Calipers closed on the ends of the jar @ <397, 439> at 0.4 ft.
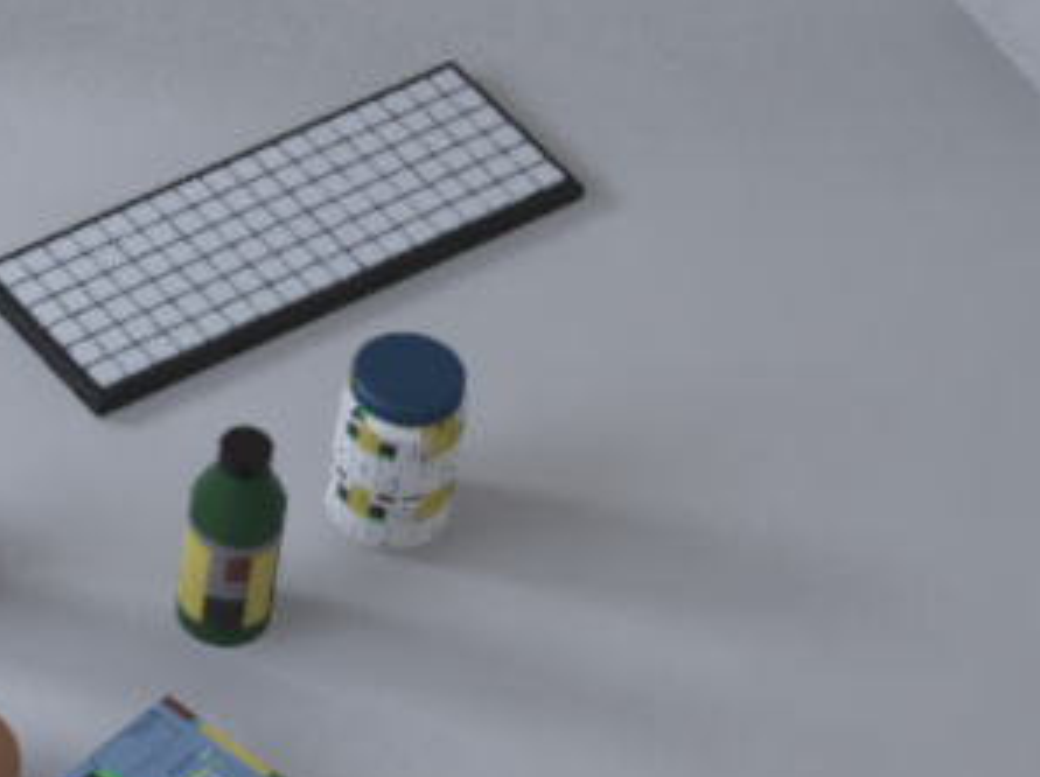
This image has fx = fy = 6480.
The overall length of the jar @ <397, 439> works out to 0.4 ft.
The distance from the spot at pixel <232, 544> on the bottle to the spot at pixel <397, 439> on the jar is 0.4 ft.
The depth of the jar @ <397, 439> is 11.7 ft.
